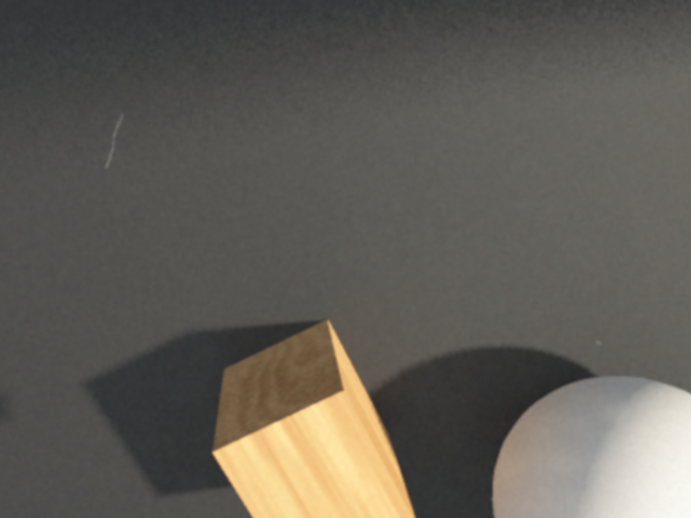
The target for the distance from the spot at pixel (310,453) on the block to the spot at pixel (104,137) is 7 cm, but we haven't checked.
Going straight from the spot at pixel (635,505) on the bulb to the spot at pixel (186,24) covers 13 cm.
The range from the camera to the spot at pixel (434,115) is 16 cm.
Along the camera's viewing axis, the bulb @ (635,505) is 13 cm out.
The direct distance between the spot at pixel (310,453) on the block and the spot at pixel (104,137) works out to 8 cm.
